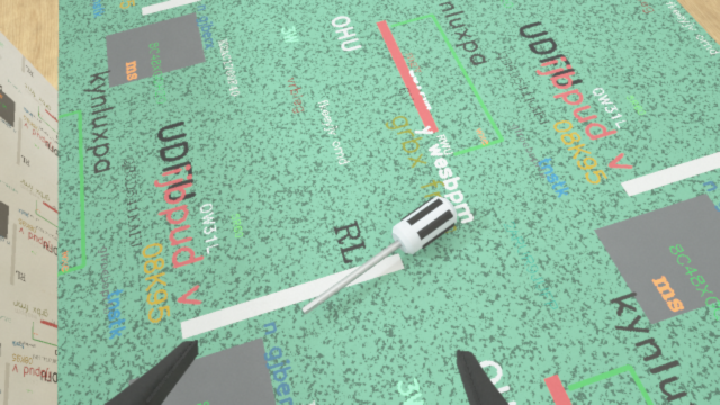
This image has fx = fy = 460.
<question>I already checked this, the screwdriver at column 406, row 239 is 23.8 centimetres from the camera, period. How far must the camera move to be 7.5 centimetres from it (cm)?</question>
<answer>16.3 centimetres.</answer>
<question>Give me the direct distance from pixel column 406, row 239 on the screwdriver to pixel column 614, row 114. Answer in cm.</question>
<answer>About 16.1 centimetres.</answer>
